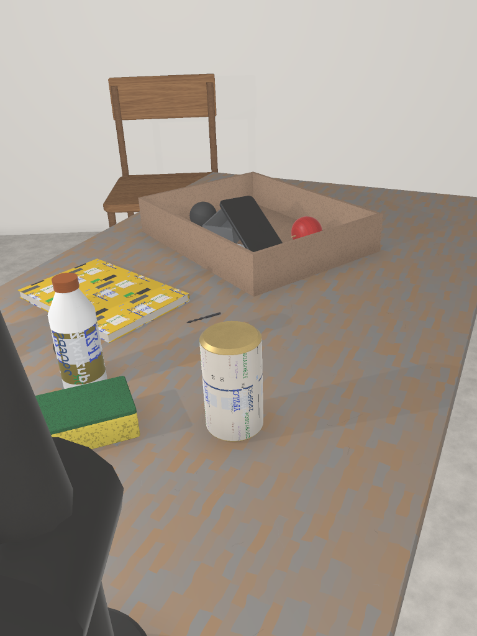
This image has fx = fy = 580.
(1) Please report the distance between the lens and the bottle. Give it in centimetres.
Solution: 68.7 centimeters
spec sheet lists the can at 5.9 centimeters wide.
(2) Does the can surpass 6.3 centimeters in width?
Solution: No
